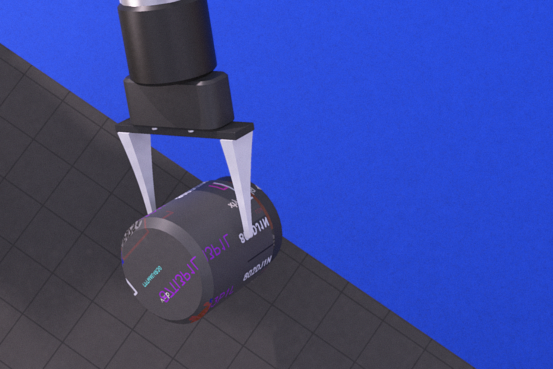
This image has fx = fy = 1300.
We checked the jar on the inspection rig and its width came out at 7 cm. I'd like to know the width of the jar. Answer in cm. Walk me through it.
Actual size ≈ 7.0 cm (as stated)
There's nothing to calculate: the width is 7.0 cm.
